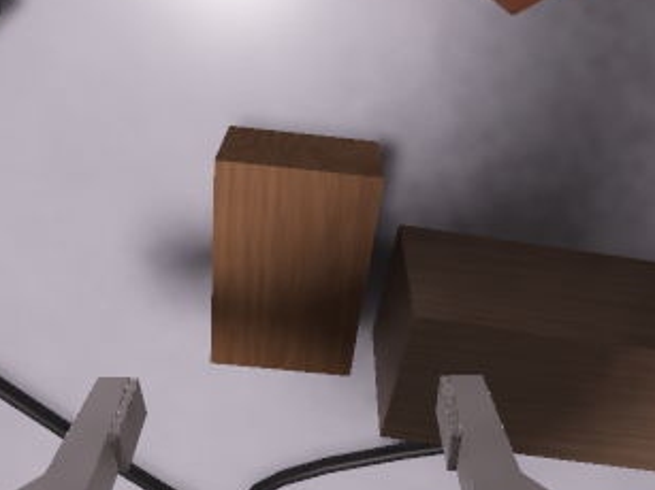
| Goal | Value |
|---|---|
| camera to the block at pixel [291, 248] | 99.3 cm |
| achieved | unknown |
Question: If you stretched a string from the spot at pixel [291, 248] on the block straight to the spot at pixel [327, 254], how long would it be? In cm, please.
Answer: 0.9 cm.

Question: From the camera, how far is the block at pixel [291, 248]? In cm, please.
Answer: 15.2 cm.

